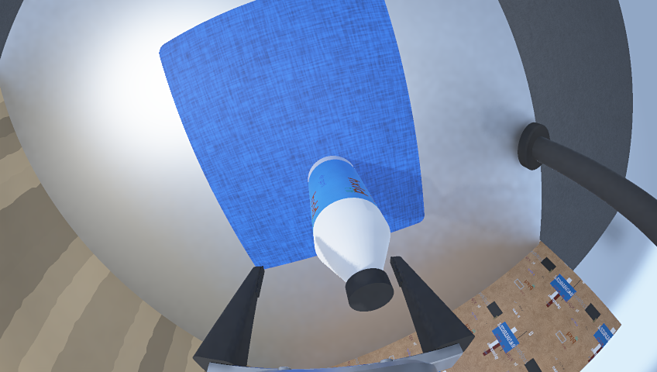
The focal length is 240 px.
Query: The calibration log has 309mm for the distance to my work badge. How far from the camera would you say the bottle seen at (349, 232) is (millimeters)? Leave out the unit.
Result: 166
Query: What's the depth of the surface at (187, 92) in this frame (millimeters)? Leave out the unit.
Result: 241
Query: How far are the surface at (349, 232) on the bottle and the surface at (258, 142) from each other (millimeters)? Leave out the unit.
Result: 176
